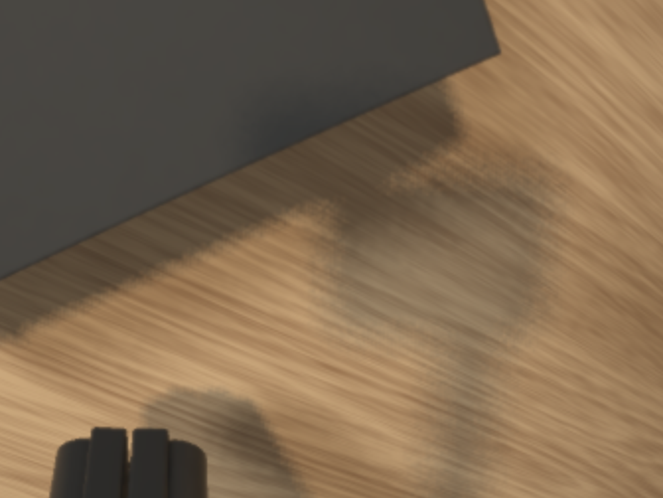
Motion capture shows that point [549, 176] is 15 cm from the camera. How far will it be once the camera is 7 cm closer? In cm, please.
8 cm
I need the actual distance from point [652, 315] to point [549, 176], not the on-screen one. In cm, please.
5.9 cm
